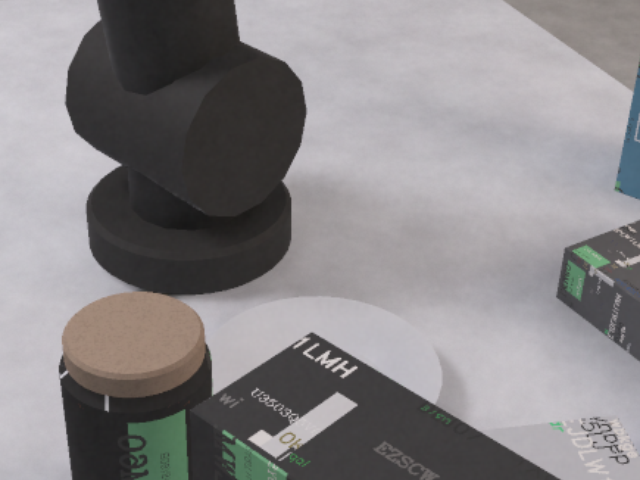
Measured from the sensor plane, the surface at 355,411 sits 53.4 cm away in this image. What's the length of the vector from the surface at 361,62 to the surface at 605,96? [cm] 28.3
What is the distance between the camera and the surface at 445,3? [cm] 159.2
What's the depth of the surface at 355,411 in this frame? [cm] 53.4
